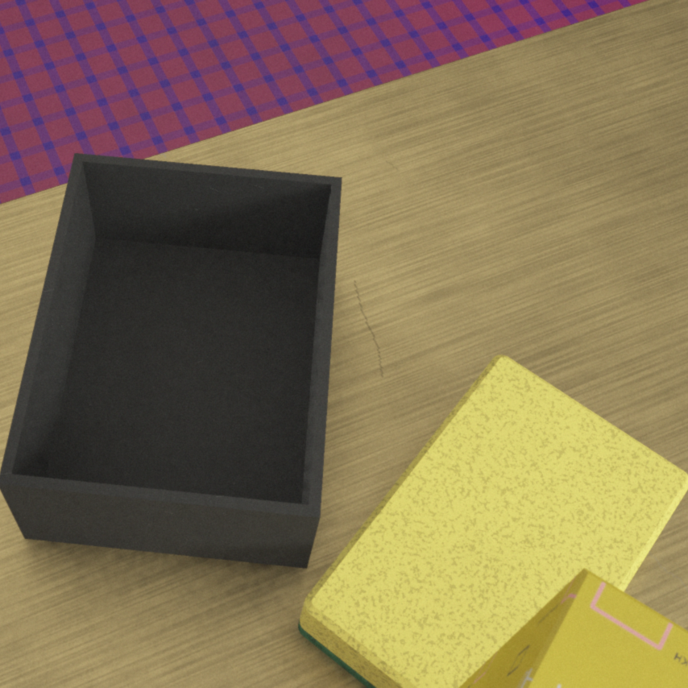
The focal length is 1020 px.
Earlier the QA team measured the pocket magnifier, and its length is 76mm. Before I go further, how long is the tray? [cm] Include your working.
Distance: about 33.0 cm
Endpoints: (153, 552), (194, 163)
Apparent span = sqrt((194 - 153)^2 + (552 - 163)^2) = 391 px
Real span = distance * apparent span / focal length = 33.0 * 391 / 1020 = 12.7 cm
